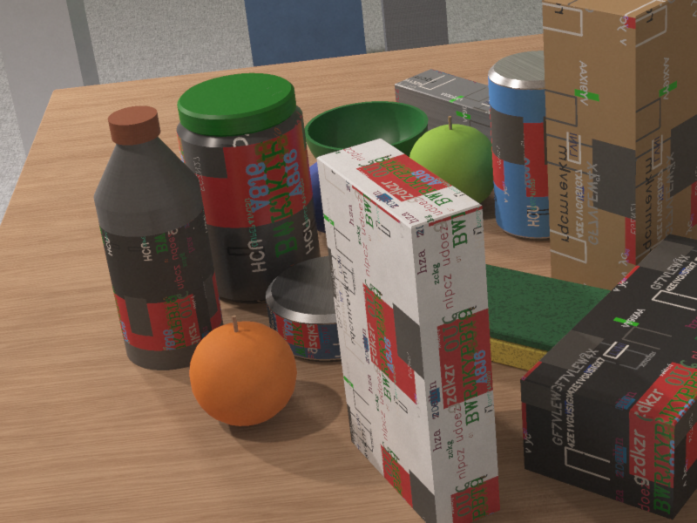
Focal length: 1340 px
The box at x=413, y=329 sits 63.4 cm from the camera.
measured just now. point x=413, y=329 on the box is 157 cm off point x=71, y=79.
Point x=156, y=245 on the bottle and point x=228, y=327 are 7.4 cm apart.
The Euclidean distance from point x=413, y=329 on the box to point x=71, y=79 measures 157 cm.
